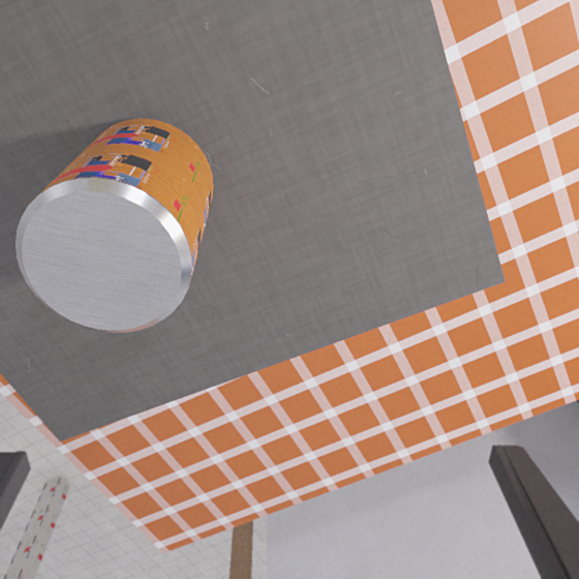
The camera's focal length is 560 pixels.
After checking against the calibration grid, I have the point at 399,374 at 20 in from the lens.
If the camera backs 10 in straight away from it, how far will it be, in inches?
30
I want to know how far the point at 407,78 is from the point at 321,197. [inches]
4
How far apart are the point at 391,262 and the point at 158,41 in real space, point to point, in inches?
9.2
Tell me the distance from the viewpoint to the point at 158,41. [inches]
14.4
